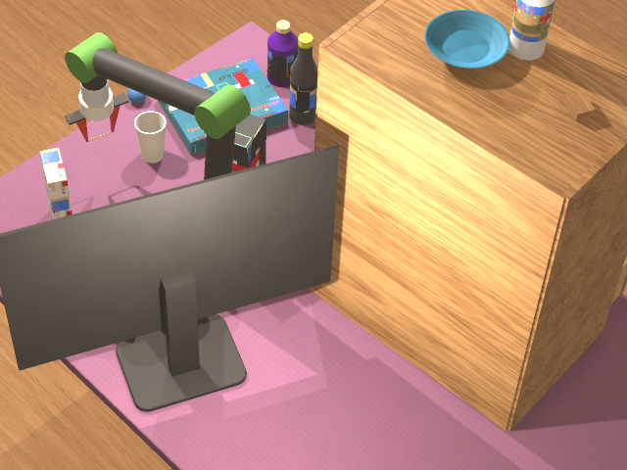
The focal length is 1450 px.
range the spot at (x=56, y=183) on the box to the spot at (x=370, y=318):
2.2 ft
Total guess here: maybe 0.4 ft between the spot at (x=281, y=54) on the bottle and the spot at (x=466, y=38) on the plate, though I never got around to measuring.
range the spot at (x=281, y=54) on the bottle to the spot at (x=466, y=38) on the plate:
2.8 ft
